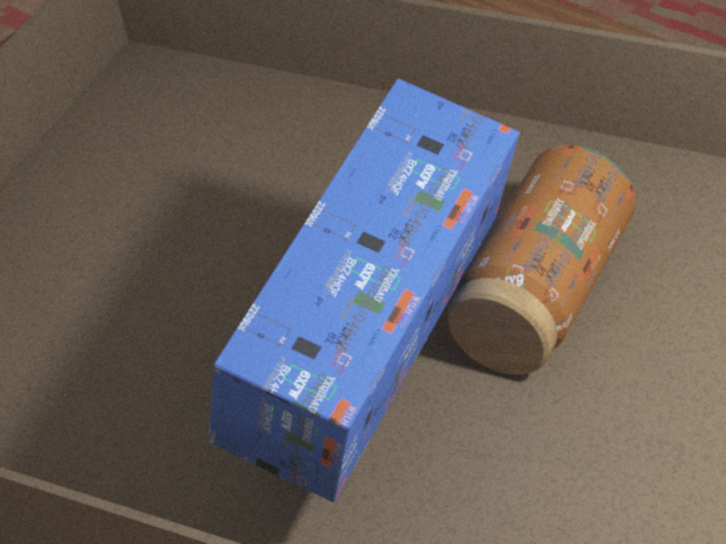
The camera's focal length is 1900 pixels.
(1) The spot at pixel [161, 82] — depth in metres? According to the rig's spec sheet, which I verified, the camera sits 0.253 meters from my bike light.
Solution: Roughly 1.219 meters
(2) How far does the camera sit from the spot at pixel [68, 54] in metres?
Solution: Roughly 1.201 meters
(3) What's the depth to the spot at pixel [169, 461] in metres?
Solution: Roughly 0.979 meters
